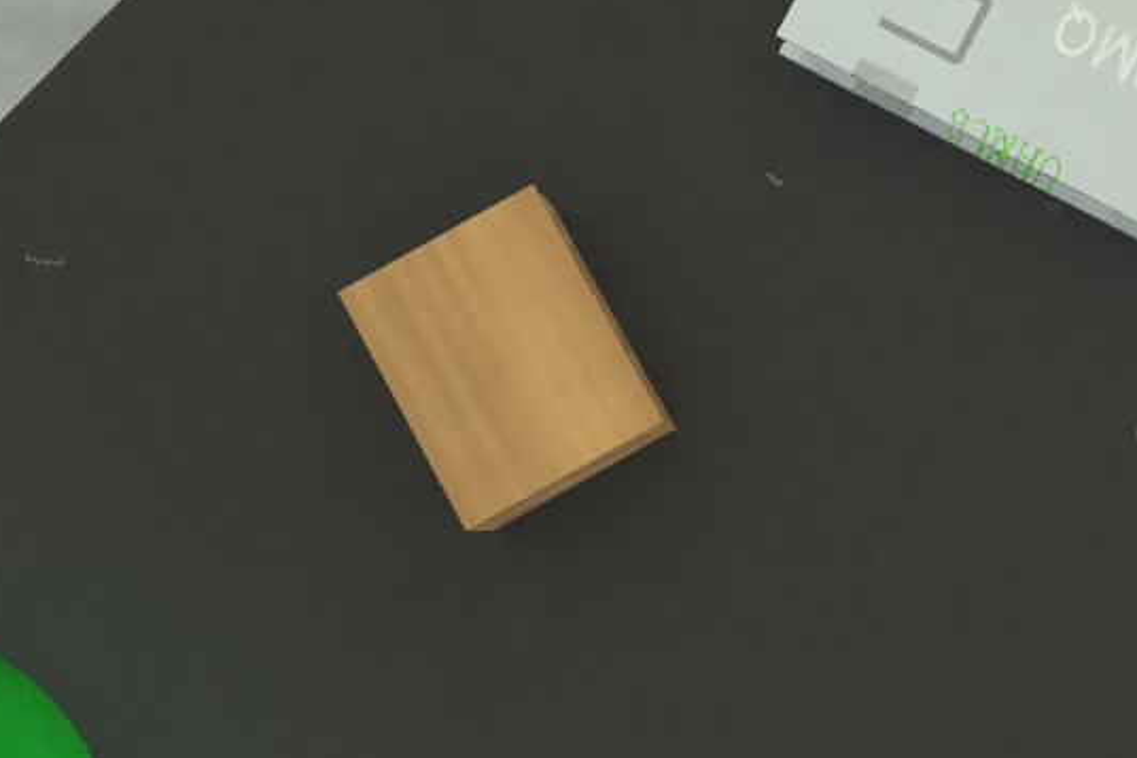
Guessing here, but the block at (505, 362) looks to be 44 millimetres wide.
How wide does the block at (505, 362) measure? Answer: 32 millimetres
